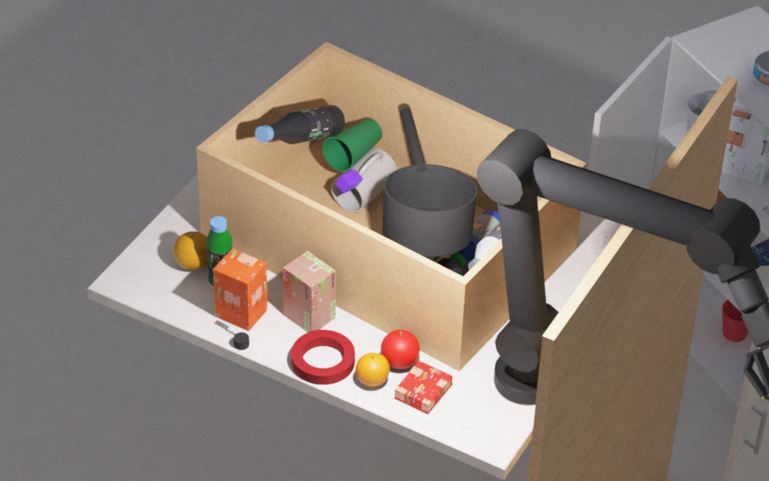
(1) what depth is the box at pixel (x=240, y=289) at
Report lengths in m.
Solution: approx. 3.75 metres
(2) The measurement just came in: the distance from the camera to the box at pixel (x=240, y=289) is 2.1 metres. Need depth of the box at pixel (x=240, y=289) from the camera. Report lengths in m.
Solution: 2.1 metres
